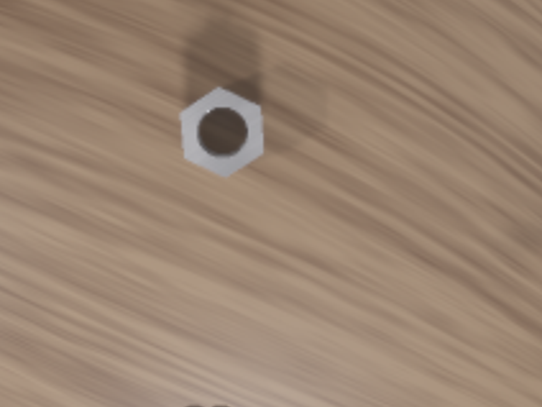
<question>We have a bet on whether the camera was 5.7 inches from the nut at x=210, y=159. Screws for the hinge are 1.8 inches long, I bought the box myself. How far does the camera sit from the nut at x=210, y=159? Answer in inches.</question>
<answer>It's 4.9 inches away.</answer>
